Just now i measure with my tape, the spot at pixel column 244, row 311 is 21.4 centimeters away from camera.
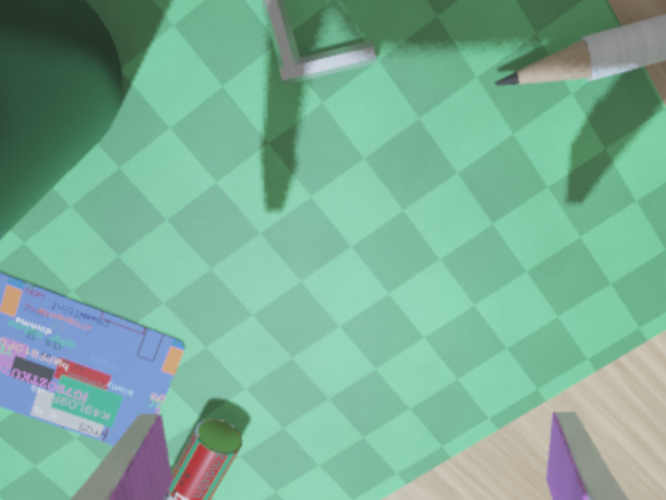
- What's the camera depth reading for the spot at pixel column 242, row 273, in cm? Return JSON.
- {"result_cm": 20.9}
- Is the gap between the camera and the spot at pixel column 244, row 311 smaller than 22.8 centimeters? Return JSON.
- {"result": true}
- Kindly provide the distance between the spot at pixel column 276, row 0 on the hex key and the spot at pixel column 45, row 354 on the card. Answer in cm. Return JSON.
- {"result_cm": 13.6}
